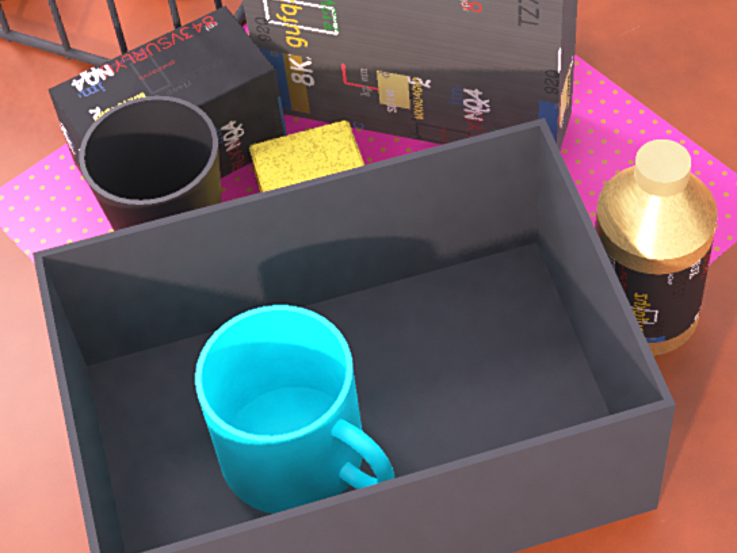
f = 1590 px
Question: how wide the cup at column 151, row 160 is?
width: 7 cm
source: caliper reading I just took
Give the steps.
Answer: Real span ~ 7.0 cm (from the question)
Answer: 7.0 cm
